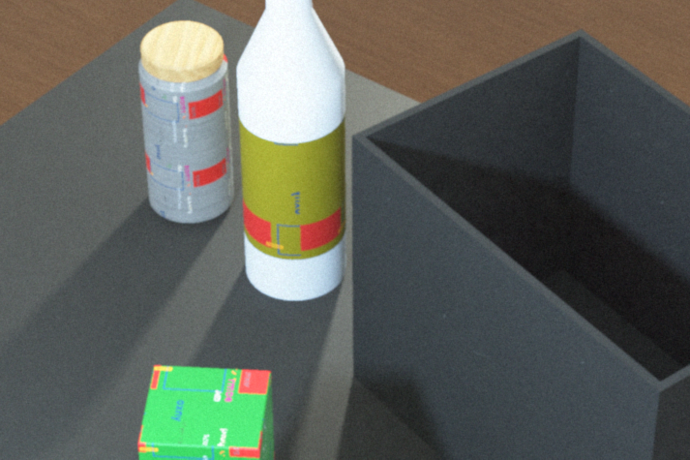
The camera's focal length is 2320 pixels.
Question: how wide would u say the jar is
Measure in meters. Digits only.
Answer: 0.06

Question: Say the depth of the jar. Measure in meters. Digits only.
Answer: 1.73

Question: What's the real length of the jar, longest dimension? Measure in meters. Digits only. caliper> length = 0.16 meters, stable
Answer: 0.16

